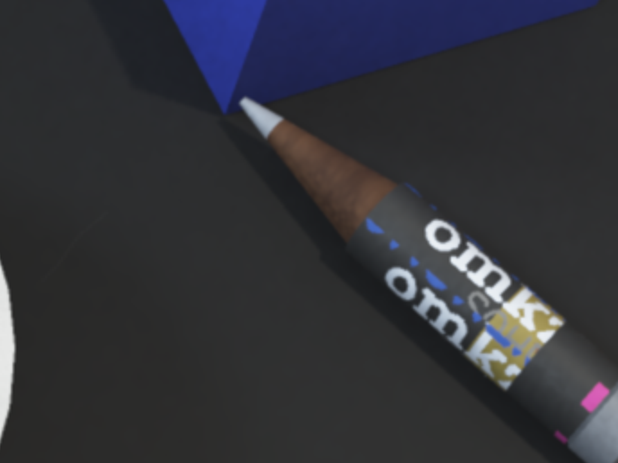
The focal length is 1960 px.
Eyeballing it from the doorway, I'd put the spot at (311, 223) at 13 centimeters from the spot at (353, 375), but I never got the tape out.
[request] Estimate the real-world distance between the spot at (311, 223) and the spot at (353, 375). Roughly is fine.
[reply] 3 centimeters
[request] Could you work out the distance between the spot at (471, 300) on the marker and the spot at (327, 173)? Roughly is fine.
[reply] 4 centimeters
